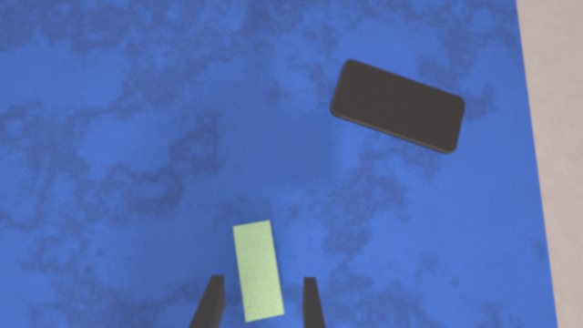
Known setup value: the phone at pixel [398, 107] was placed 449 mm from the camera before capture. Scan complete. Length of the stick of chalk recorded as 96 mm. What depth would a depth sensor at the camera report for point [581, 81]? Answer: 1800 mm
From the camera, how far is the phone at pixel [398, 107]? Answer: 449 mm
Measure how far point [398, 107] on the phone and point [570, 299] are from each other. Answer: 1831 mm
